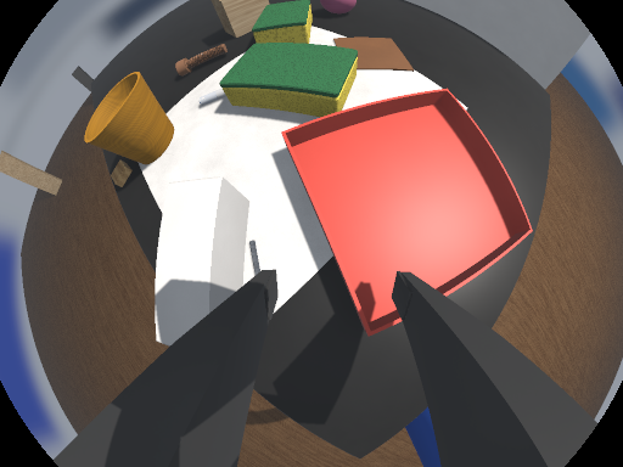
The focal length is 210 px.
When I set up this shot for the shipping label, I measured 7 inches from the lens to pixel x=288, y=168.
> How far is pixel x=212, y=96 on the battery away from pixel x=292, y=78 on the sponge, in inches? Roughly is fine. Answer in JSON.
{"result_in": 4}
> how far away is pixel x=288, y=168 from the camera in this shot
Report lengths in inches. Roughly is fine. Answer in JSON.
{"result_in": 7}
